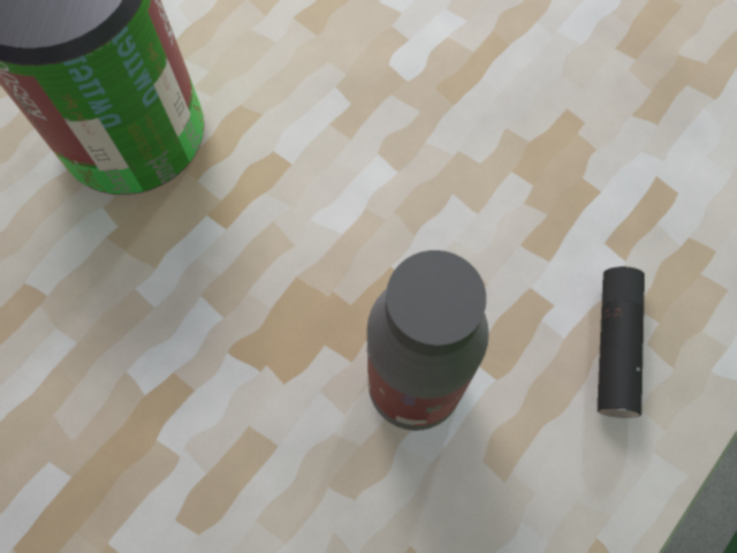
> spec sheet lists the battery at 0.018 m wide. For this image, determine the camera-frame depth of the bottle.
0.219 m from the camera.
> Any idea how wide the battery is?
It's 0.018 m.
